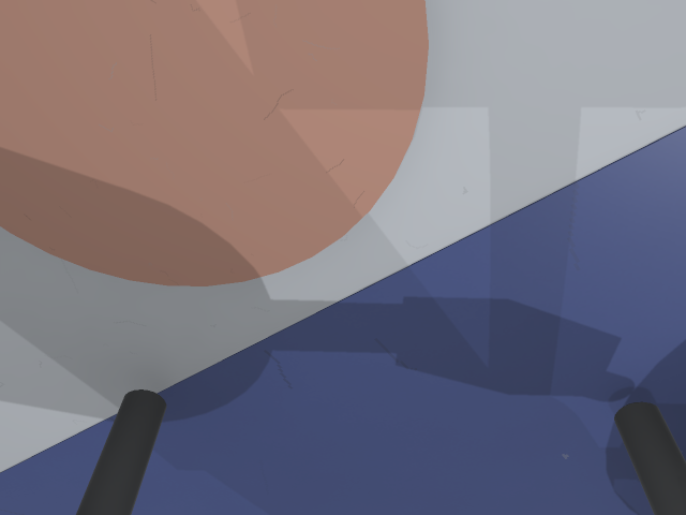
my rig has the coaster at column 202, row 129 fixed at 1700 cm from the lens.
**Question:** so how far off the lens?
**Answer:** About 9.3 cm, going by the photo. Is 1700 cm a typo?

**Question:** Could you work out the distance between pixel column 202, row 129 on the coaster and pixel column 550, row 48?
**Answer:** 5.7 cm

